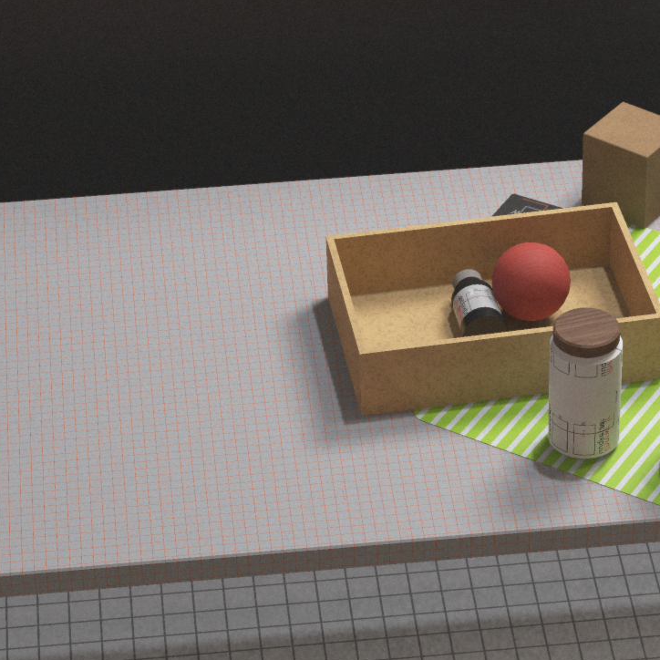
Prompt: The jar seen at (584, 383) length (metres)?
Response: approx. 0.15 m

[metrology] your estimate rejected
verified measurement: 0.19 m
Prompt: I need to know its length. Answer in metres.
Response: 0.19 m

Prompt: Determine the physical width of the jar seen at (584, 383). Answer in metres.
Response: approx. 0.09 m

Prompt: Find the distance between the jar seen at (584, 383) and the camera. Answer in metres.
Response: approx. 3.77 m

